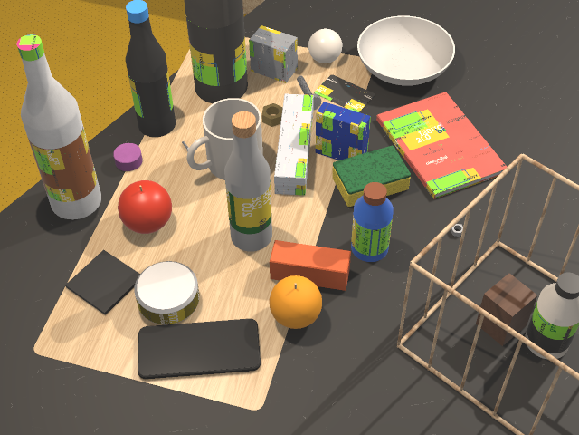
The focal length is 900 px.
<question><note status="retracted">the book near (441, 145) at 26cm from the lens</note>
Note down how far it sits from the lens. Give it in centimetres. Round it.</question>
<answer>138cm</answer>
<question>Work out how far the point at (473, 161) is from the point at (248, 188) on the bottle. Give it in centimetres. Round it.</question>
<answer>39cm</answer>
